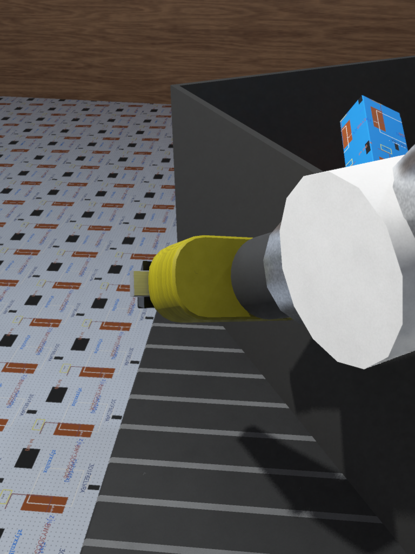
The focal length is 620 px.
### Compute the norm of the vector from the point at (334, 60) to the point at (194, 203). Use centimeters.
302.2 centimetres.

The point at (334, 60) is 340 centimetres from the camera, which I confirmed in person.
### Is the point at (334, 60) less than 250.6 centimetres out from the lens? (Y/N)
N.

